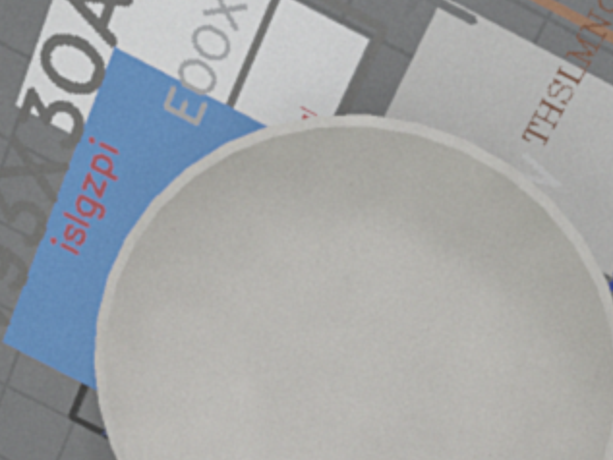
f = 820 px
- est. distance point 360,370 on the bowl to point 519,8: 12 cm
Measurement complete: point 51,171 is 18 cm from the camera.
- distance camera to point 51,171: 18 cm
